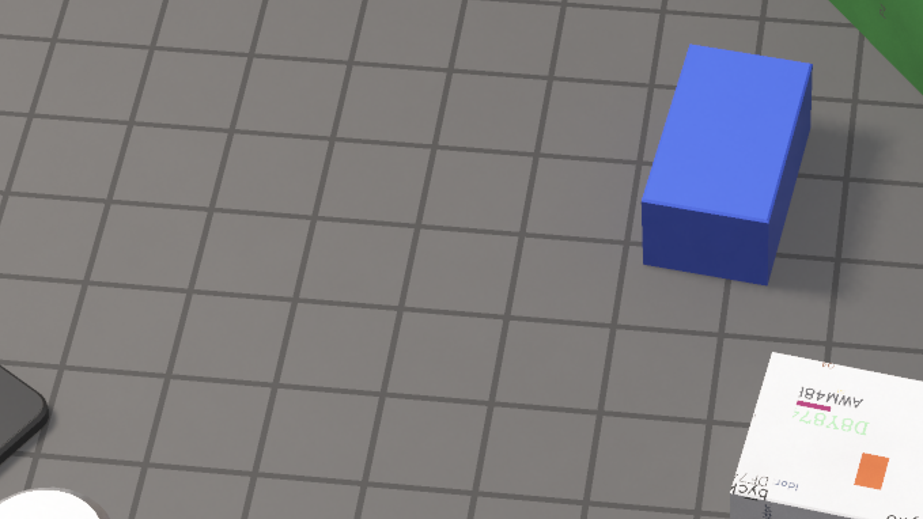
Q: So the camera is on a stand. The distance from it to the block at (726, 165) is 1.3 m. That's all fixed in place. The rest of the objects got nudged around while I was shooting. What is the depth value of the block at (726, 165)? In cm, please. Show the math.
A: Distance = 130.0 cm (your figure)
No estimate is needed, so the answer is 130.0 cm.
